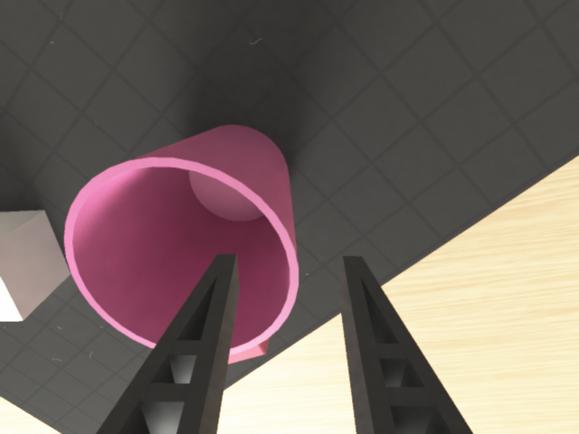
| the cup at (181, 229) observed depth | 20.7 cm |
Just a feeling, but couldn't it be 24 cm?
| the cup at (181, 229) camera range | 20.7 cm |
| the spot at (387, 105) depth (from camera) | 19.8 cm |
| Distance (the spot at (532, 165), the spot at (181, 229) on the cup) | 18.8 cm |
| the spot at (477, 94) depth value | 19.2 cm |
